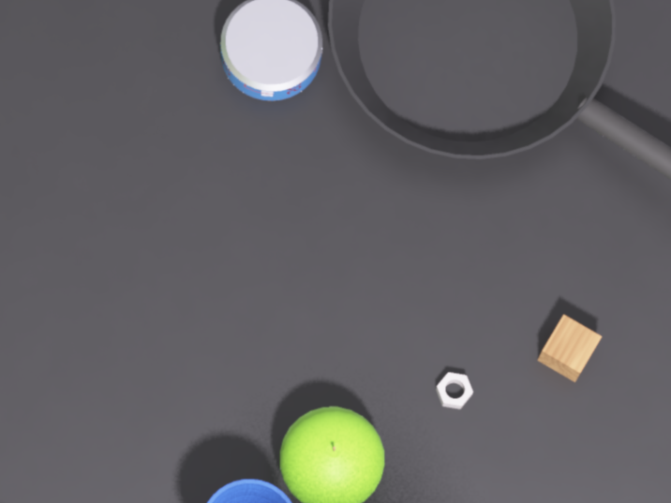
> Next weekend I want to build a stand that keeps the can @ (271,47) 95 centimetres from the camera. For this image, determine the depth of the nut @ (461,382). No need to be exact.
249 centimetres
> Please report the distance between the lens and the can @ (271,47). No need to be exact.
253 centimetres
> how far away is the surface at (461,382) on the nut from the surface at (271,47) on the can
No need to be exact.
32 centimetres
